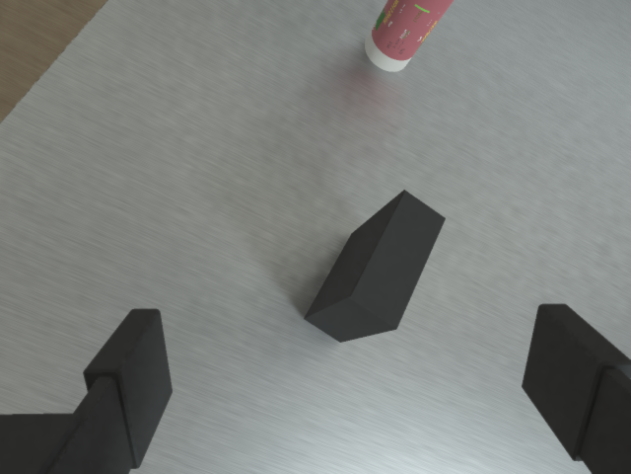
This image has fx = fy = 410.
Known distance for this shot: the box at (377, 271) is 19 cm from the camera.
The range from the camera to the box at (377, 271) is 19 cm.
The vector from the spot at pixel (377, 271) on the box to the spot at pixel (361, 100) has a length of 17.1 cm.
